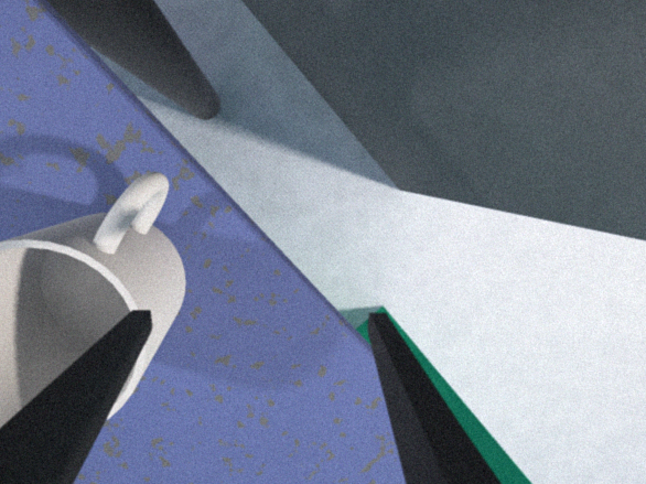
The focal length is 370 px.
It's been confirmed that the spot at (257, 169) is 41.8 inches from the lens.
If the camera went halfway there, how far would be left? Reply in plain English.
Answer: That would be 20.9 inches.
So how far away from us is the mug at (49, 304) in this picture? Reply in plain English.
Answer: The camera is 8.4 inches from the mug at (49, 304).
